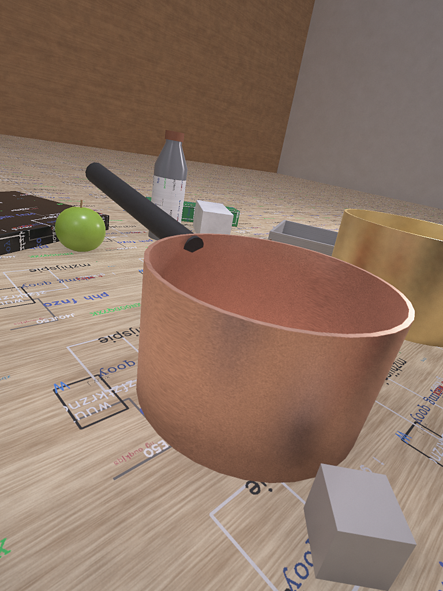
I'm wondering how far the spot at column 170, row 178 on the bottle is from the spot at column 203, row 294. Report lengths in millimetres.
314 millimeters
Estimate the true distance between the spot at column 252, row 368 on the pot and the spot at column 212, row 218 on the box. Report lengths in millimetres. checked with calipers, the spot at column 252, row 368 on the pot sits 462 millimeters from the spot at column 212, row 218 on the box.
462 millimeters
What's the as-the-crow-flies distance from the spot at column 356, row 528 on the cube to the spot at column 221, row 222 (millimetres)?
505 millimeters
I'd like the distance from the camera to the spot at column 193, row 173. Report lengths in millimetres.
1907 millimeters
